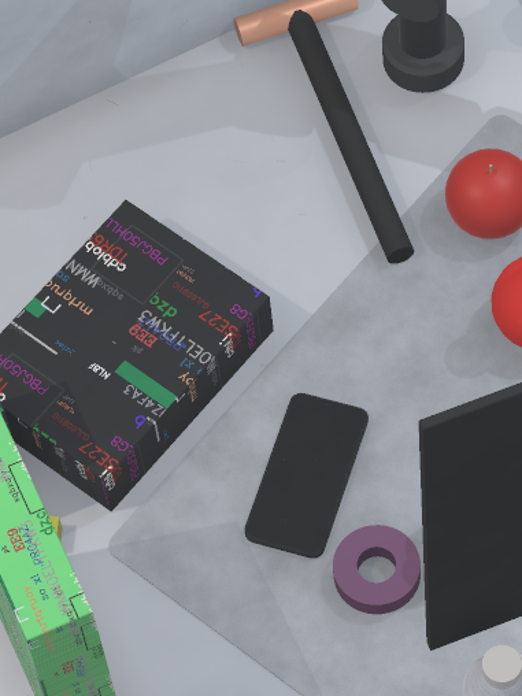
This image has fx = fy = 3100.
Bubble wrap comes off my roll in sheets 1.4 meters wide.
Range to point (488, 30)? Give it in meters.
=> 2.78 meters.
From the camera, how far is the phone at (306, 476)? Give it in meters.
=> The phone at (306, 476) sits about 2.57 meters away.
